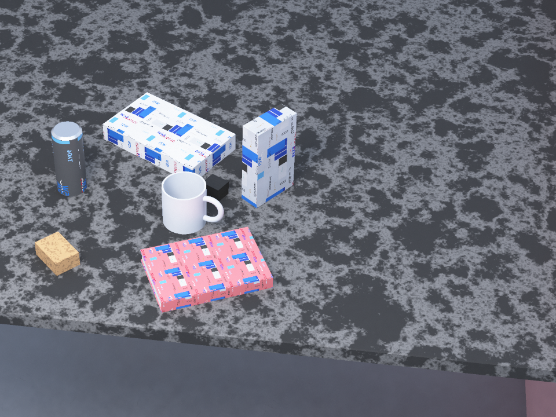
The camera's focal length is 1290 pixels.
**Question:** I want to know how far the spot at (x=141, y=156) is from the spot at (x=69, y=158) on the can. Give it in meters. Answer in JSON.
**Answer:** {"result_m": 0.18}

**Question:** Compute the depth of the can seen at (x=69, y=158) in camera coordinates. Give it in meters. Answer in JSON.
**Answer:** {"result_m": 2.23}

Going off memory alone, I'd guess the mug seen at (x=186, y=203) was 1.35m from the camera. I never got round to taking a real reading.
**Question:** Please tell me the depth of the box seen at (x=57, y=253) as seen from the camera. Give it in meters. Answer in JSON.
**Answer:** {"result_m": 2.14}

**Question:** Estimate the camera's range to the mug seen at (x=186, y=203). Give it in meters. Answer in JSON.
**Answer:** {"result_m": 2.18}

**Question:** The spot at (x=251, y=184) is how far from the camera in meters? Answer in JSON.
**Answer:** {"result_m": 2.26}

